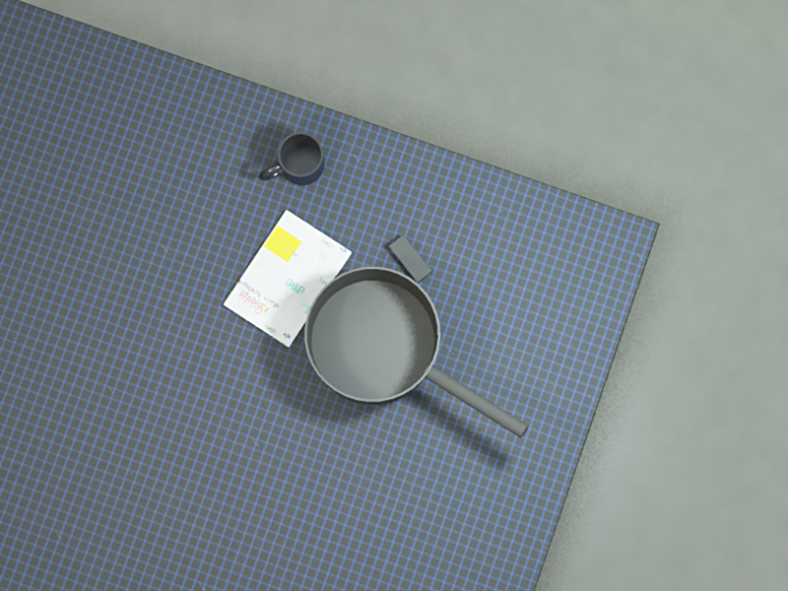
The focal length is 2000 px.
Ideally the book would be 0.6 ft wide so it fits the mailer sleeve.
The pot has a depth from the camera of 10 ft.
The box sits 10 ft from the camera.
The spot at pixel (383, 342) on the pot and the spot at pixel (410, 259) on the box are 0.4 ft apart.
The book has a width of 0.4 ft.
